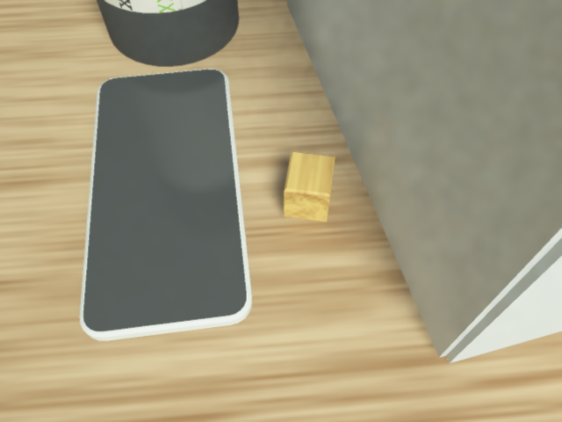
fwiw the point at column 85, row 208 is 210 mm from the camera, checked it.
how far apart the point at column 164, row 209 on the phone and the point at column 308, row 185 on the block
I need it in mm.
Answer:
58 mm.
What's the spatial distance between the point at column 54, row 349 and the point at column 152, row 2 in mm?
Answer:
148 mm.
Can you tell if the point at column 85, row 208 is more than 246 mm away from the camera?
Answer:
Nope.
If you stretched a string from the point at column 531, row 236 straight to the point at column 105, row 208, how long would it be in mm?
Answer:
155 mm.
